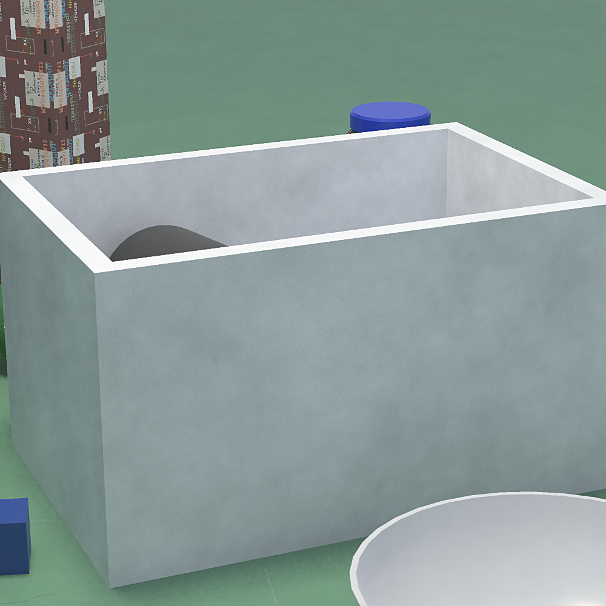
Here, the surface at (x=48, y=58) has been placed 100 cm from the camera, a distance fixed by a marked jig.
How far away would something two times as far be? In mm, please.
2000
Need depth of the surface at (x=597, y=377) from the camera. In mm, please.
827
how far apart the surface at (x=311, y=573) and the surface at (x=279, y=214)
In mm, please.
213
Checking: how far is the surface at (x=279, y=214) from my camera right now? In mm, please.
911
